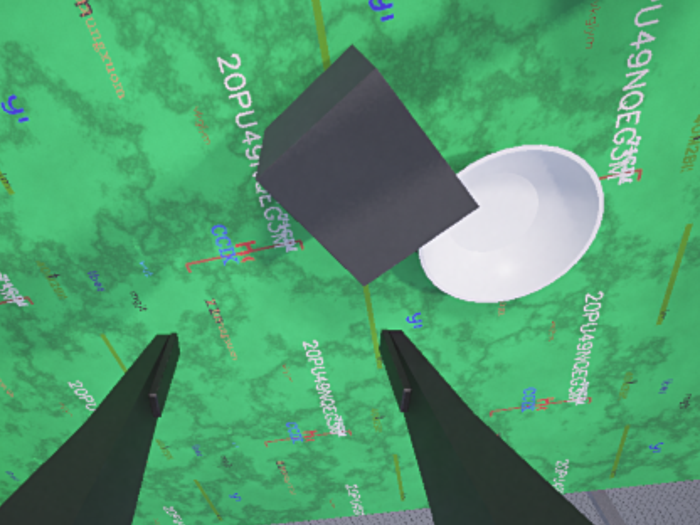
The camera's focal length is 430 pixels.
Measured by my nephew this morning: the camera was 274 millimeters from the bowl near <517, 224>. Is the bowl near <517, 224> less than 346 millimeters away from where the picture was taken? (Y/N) Y
